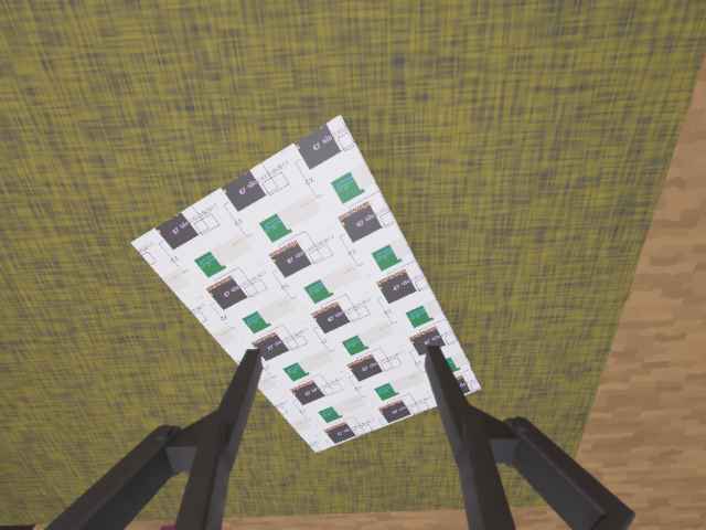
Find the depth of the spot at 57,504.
I'd say 41.2 cm.
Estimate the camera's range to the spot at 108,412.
Estimated at 34.8 cm.
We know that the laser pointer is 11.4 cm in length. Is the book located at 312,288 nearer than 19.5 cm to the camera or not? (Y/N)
N.
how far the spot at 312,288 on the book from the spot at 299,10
The distance is about 18 cm.
